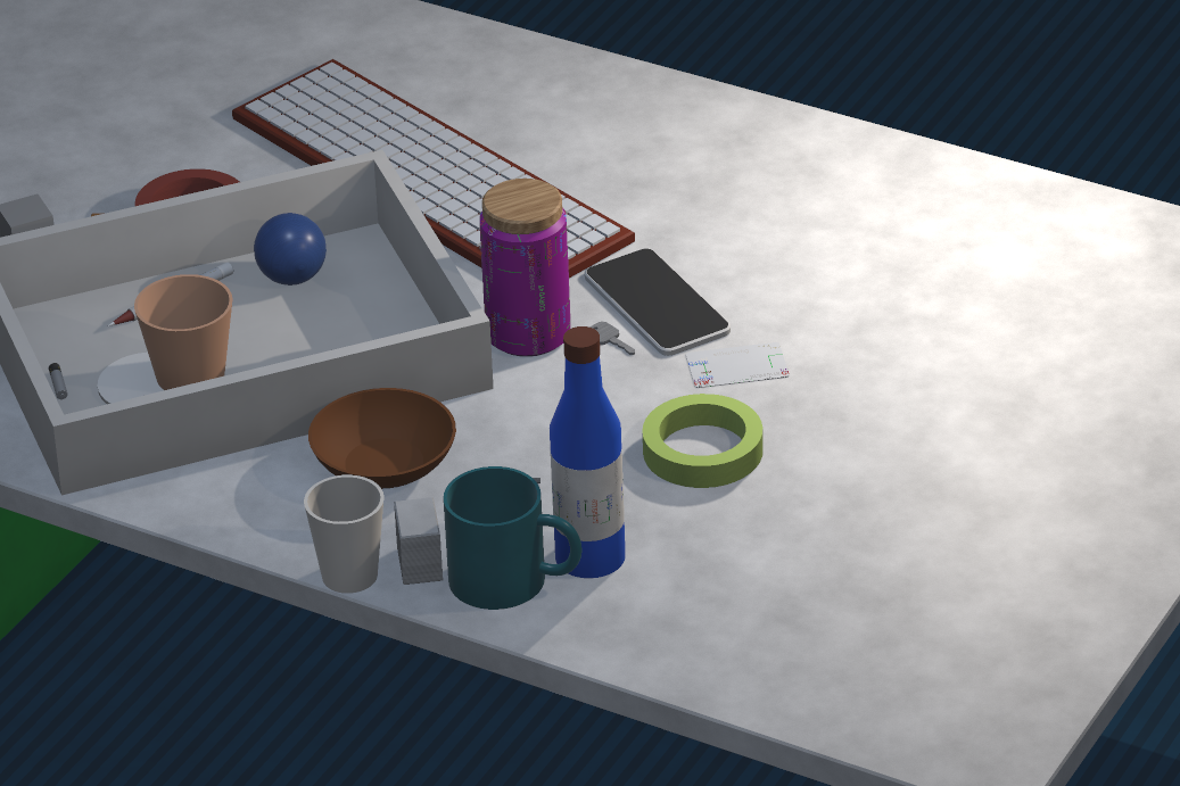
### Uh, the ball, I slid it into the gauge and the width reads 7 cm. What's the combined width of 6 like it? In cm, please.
42 cm

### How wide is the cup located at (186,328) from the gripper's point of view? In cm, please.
8 cm

